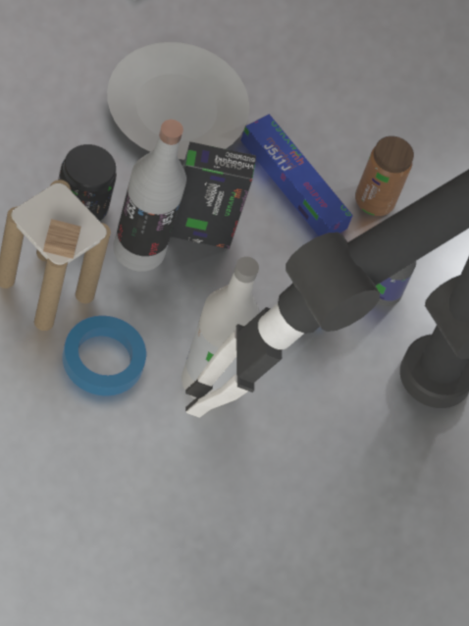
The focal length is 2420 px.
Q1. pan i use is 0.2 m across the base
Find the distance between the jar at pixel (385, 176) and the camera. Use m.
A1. 3.5

